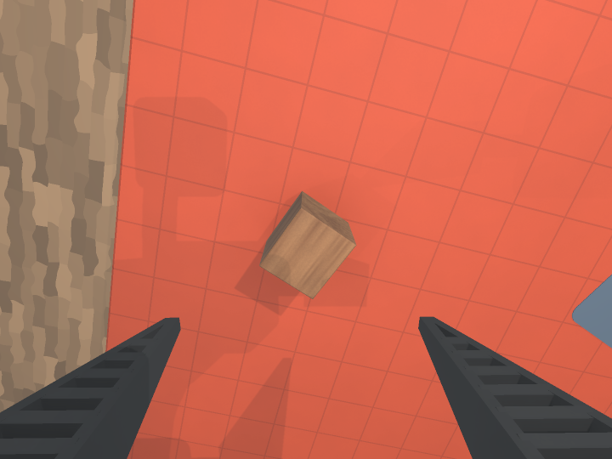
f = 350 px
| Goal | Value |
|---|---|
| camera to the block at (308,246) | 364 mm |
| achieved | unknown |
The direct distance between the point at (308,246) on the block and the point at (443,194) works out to 93 mm.
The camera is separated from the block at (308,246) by 183 mm.
